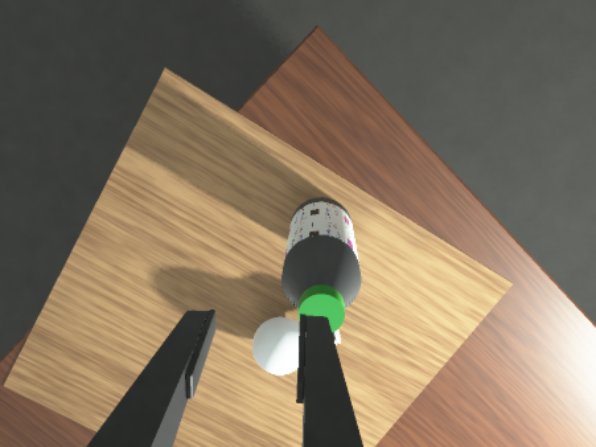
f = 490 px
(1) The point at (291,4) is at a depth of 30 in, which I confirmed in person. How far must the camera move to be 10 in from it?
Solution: 20 in
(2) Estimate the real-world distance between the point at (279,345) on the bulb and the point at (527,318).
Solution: 7.4 in
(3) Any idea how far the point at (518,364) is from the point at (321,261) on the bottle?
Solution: 8.8 in
